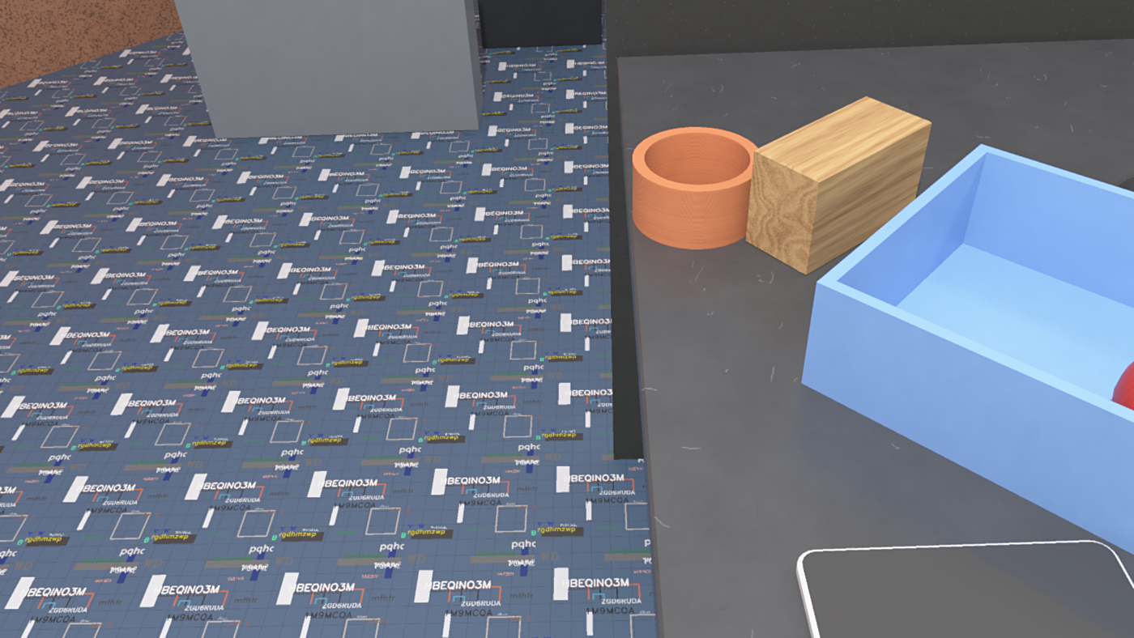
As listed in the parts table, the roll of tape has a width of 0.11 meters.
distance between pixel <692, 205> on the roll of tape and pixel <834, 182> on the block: 0.13 meters.
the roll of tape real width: 0.11 meters.
